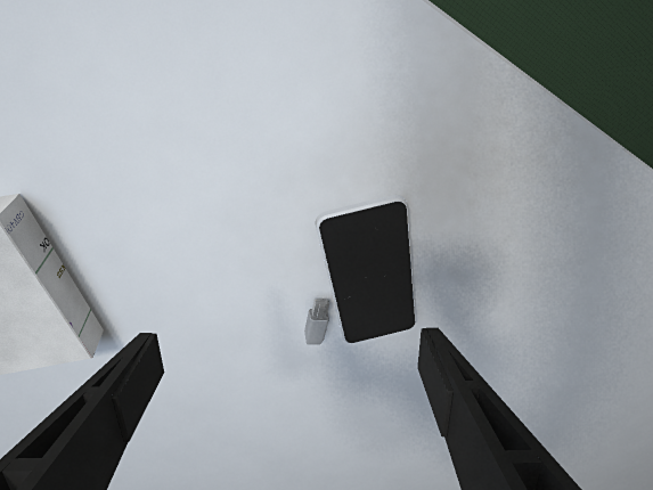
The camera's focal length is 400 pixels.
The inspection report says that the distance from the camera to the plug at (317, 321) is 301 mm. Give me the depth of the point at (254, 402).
368 mm
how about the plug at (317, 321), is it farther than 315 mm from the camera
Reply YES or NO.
NO
